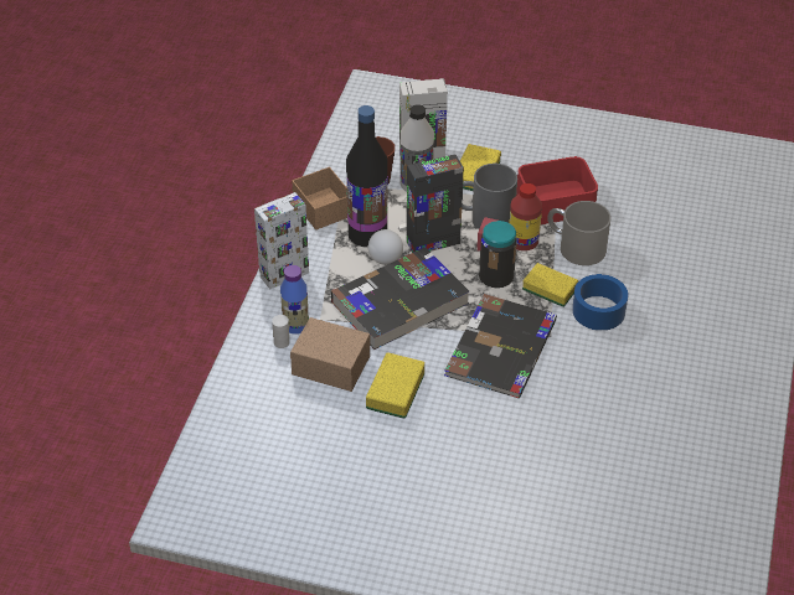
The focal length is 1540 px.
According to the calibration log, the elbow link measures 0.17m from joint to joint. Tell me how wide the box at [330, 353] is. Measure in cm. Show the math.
Distance: about 268.0 cm
Endpoints: (295, 344), (365, 364)
Apparent size = sqrt((365 - 295)^2 + (364 - 344)^2) = 73 px
Real size = distance * apparent size / focal length = 268.0 * 73 / 1540 = 12.7 cm
